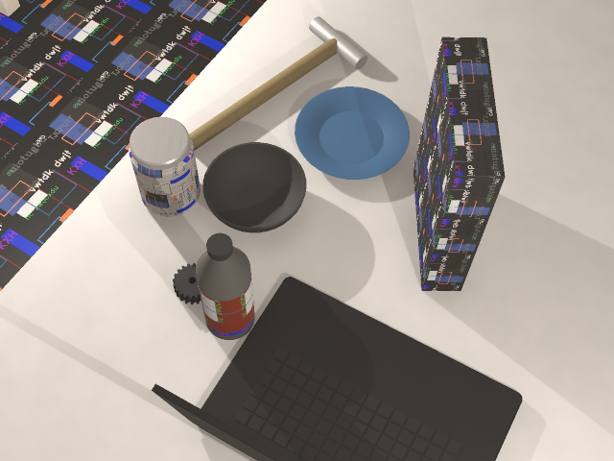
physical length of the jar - 14.6 cm
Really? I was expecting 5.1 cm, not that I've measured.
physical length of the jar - 14.6 cm
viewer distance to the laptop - 110.1 cm
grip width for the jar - 8.1 cm
